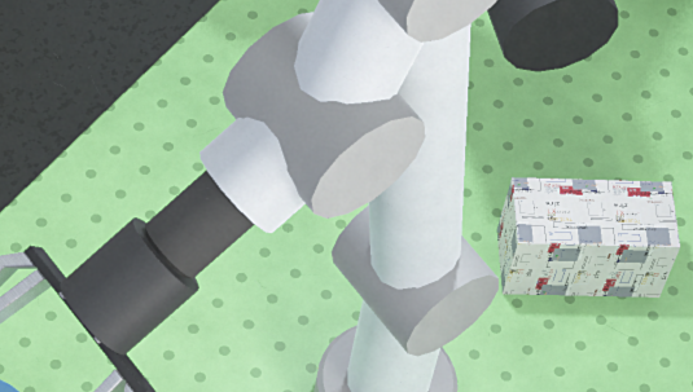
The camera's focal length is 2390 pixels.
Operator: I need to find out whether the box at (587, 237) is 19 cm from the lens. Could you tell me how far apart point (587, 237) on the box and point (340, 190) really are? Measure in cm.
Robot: 52 centimetres
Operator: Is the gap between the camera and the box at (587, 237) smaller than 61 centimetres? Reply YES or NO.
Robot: NO
